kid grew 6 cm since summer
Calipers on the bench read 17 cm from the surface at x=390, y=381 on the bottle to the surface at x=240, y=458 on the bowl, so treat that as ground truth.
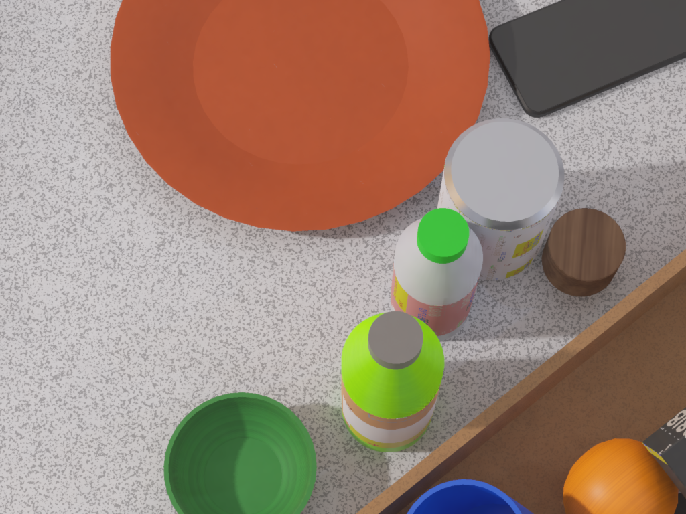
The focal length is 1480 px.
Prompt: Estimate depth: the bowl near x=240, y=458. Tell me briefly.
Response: The camera is 95 cm from the bowl near x=240, y=458.

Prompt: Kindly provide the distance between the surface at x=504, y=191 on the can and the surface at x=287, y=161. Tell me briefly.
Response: Straight line: 18 cm.

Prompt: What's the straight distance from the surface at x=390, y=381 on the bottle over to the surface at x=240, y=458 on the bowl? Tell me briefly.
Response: It's 17 cm, as stated.

